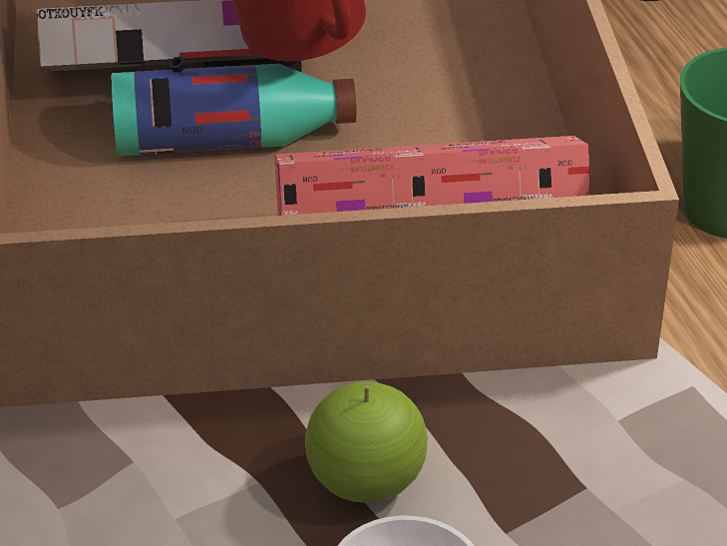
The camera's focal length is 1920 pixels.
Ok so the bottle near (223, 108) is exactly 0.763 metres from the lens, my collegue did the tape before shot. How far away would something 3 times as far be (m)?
2.289 metres
